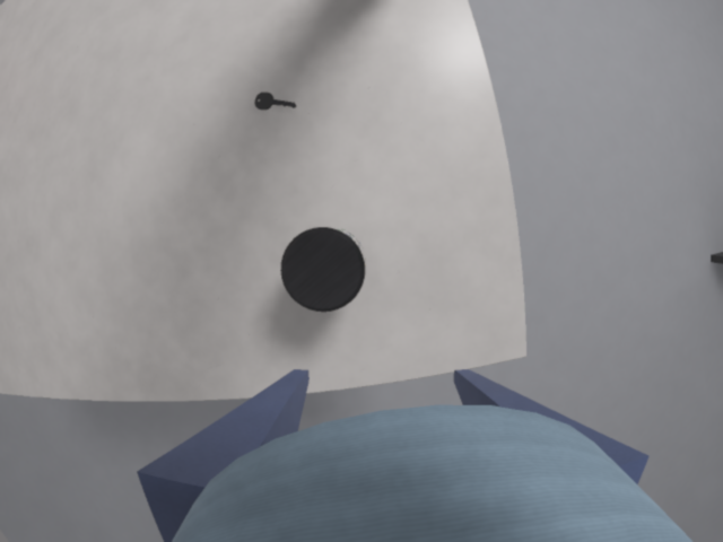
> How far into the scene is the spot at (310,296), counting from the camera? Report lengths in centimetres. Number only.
30.4
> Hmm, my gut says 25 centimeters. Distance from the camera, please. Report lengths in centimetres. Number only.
30.4
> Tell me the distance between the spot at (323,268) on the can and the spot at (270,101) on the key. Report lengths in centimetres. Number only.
23
